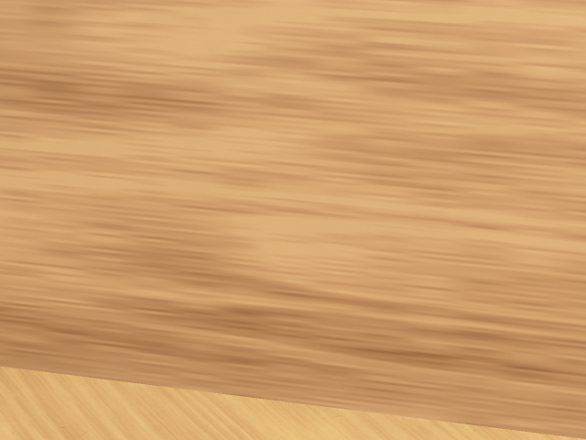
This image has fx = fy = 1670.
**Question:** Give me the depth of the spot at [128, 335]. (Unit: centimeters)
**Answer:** 65.5

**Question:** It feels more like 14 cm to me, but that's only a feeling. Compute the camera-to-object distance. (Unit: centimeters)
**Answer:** 65.5

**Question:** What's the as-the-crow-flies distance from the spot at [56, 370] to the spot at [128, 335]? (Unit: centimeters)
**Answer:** 3.7

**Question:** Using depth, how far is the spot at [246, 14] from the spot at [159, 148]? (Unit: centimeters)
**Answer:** 6.3

